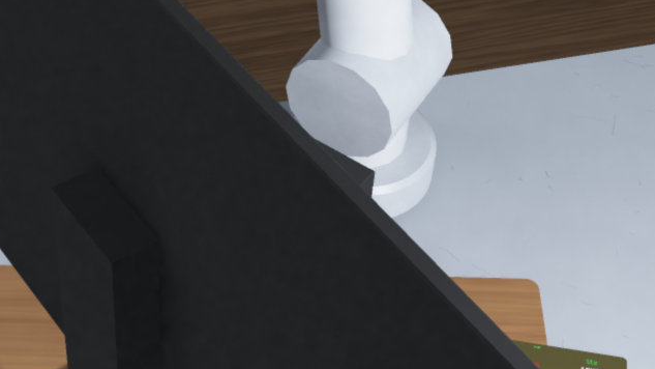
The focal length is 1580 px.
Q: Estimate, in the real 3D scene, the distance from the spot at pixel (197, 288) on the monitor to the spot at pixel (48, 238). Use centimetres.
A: 18.6 cm
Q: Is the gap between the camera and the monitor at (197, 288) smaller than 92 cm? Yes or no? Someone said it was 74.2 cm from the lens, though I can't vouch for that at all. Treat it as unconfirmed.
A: yes
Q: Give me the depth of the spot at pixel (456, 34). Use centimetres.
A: 244.2 cm
